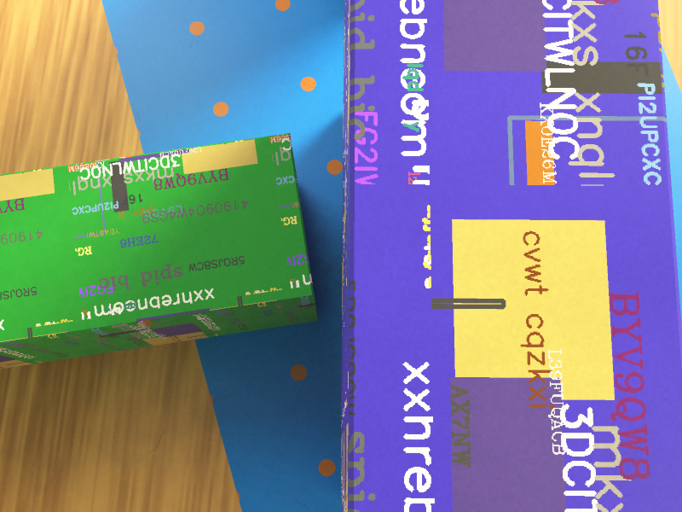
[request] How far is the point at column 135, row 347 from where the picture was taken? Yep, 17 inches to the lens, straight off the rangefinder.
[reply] 17 inches
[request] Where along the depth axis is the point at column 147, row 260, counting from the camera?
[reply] approximately 14.5 inches
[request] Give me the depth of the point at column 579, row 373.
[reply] approximately 5.4 inches
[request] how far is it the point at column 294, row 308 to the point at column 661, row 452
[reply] approximately 10.3 inches
